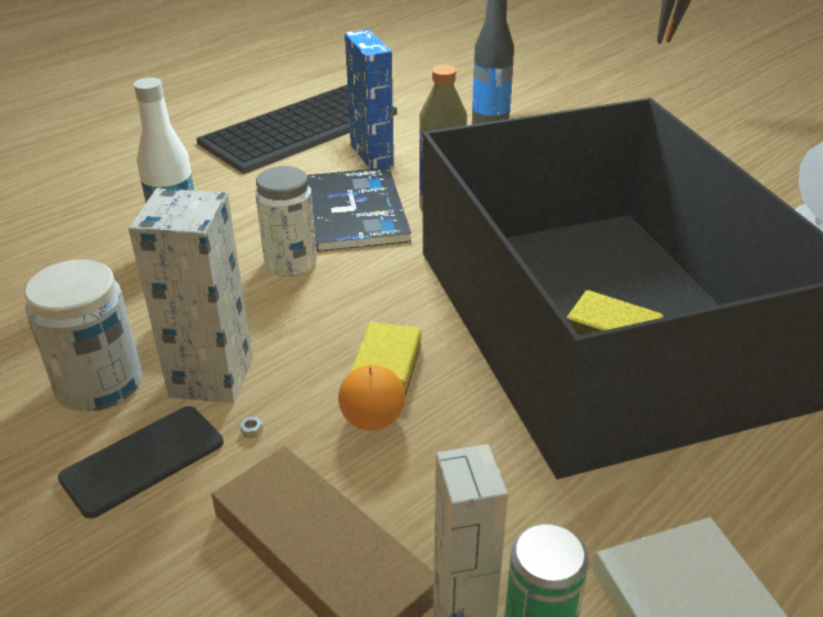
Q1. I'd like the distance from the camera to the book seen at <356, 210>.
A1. 46.7 inches.

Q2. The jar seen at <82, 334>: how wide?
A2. 3.4 inches.

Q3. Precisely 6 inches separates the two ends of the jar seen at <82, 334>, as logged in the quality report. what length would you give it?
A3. 6 inches.

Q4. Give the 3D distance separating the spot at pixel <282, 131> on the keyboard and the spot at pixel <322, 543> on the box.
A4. 31.3 inches.

